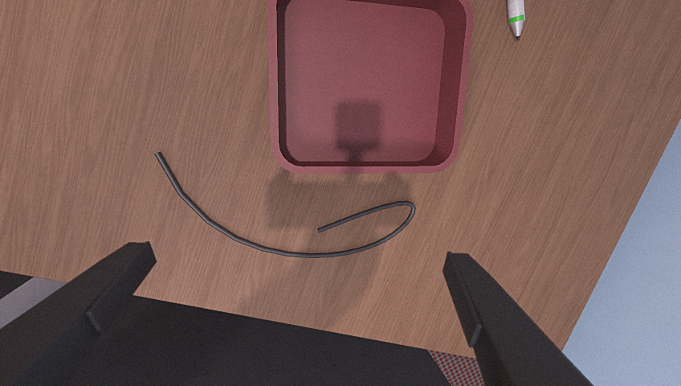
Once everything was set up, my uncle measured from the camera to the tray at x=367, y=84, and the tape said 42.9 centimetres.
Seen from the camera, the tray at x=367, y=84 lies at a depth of 42.9 centimetres.
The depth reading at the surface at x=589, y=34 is 48.5 centimetres.
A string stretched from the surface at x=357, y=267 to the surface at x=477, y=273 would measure 39.6 centimetres.
